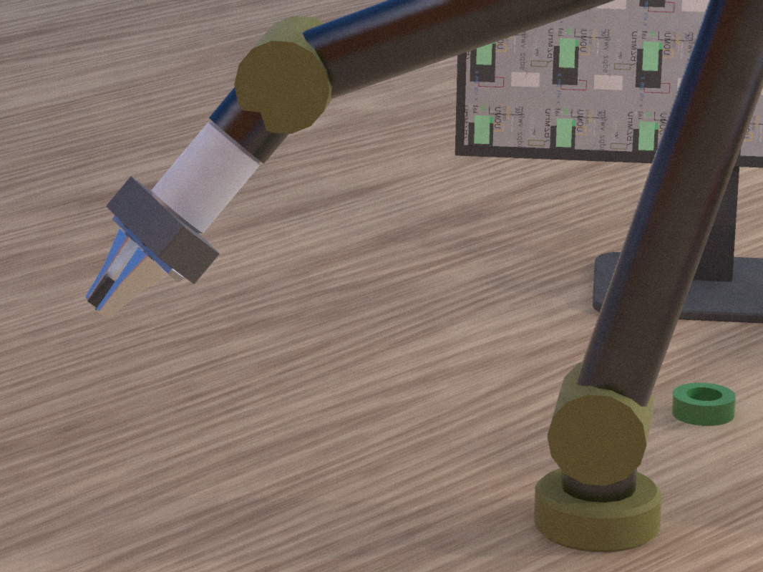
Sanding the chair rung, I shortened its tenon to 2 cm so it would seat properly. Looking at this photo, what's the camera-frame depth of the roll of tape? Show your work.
Real span ≈ 5.4 cm
Opposite edges: (672, 402), (734, 406)
Apparent span = √((734 − 672)² + (406 − 402)²) = 62 px
Focal length ≈ 2620 px
Depth = focal length × real span ÷ apparent span = 2620 × 5.4 ÷ 62 = 228.2 cm
